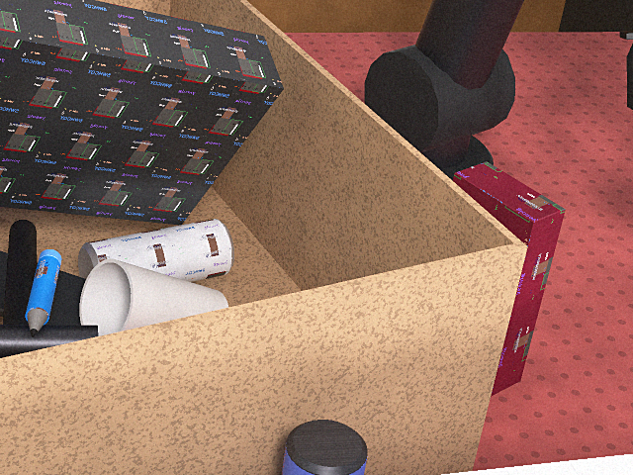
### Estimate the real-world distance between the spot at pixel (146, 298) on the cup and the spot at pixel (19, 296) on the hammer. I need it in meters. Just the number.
0.099

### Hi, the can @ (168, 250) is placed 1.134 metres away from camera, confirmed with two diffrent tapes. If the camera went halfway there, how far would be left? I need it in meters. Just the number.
0.567

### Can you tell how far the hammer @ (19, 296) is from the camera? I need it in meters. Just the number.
0.976

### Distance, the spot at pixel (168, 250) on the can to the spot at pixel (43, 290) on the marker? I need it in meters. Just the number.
0.224

